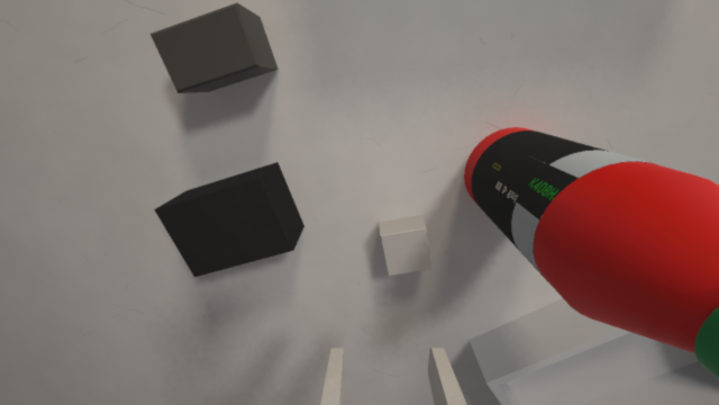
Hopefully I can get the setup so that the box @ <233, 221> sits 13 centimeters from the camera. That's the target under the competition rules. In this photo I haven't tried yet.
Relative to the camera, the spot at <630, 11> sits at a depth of 16.6 centimeters.
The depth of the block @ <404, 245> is 19.7 centimeters.
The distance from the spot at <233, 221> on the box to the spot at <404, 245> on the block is 10.7 centimeters.
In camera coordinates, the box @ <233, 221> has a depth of 17.8 centimeters.
